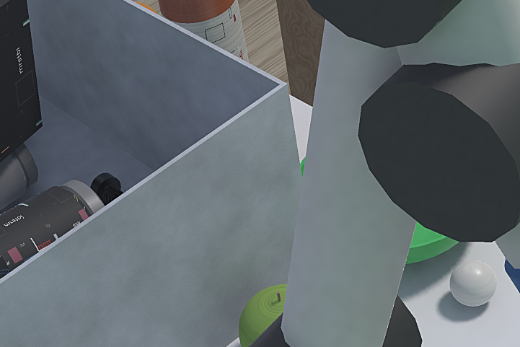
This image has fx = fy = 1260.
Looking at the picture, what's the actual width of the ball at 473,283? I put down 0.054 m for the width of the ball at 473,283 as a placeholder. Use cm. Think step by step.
Distance ≈ 107.5 cm
Edge pixels: (449, 283), (496, 283)
Size in pixels = 496 - 449 = 47 px
Real size = distance · size in pixels / focal length = 107.5 · 47 / 1260 = 4.0 cm
